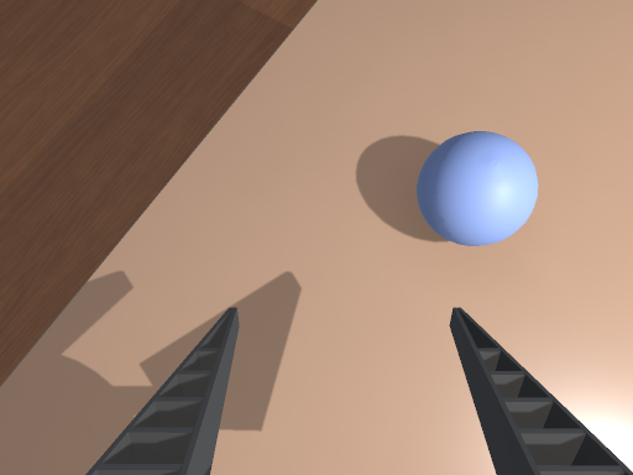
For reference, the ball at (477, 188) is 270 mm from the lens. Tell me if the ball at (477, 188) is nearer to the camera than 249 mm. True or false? False.
